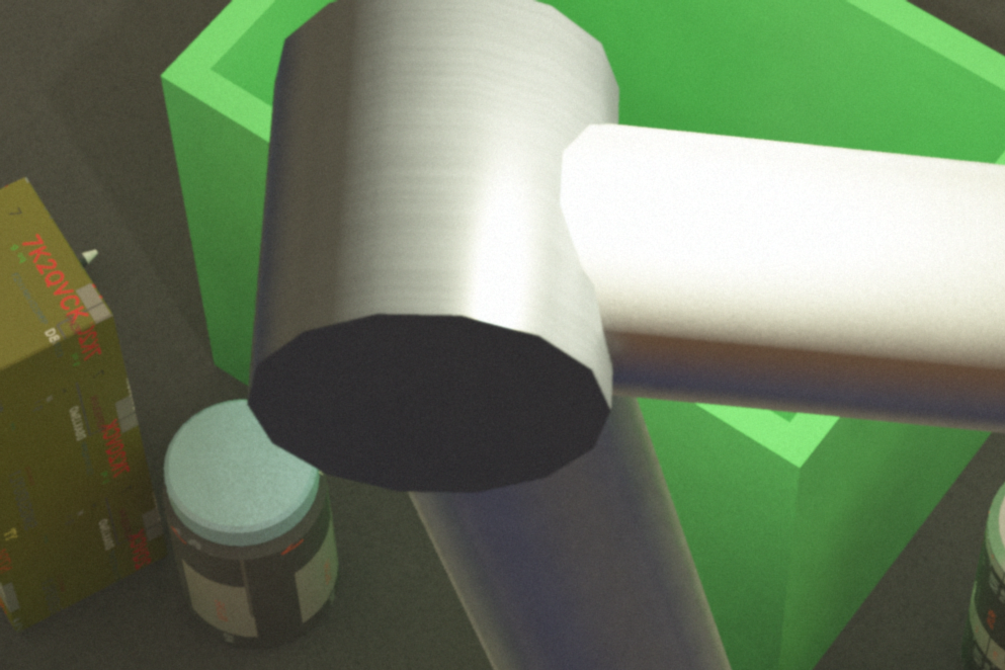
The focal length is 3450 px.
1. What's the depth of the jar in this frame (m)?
1.38 m
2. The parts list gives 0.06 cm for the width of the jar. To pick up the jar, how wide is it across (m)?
About 0.06 m, going by the photo. Is 0.06 cm a typo?
